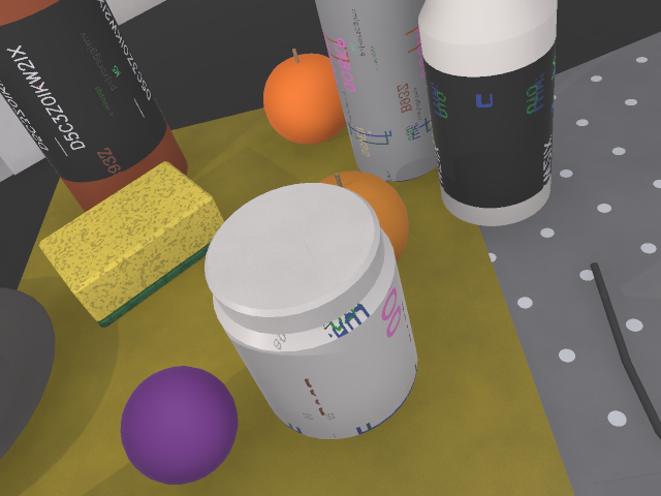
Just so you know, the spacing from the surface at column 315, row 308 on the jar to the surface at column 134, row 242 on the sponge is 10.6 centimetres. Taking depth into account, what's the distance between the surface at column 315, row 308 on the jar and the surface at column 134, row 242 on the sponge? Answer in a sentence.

As the crow flies, the surface at column 315, row 308 on the jar to the surface at column 134, row 242 on the sponge is 10.6 centimetres.

